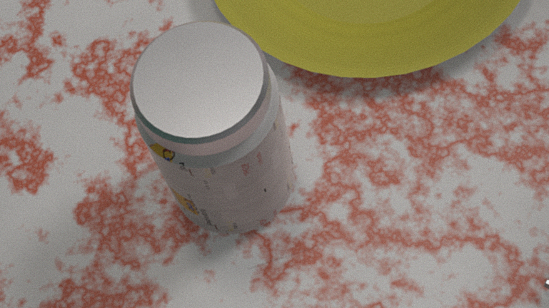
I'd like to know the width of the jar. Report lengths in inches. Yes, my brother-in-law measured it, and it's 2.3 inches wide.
2.3
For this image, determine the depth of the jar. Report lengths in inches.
14
